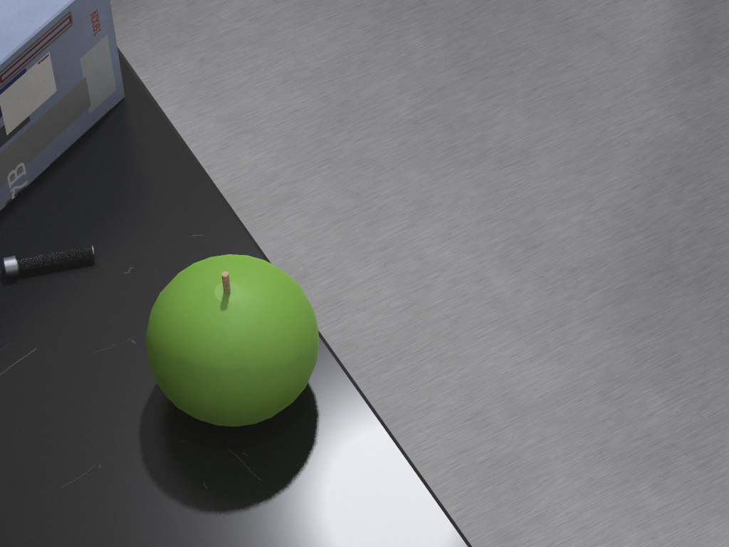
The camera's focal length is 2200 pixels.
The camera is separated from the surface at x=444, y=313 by 1.898 metres.
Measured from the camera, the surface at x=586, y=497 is 1.78 metres away.
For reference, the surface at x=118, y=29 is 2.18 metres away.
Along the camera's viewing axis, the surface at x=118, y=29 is 2.18 metres out.
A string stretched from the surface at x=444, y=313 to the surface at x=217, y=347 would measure 1.17 metres.
